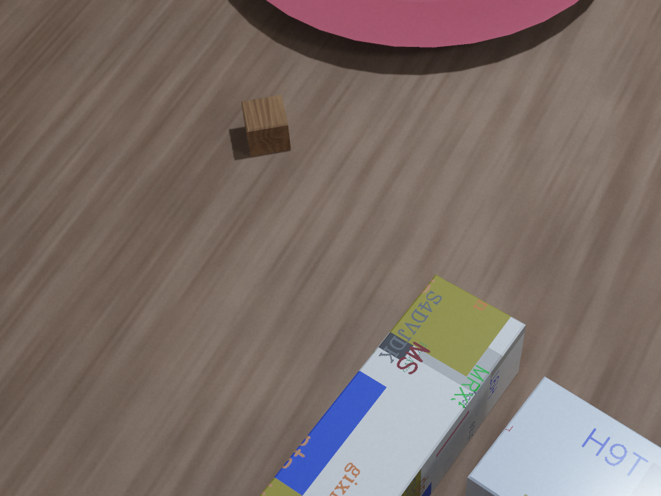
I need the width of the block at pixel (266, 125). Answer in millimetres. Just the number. 20
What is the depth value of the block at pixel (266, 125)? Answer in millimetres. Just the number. 592
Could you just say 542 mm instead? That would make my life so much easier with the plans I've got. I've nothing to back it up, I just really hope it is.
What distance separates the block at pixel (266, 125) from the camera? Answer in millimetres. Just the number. 592
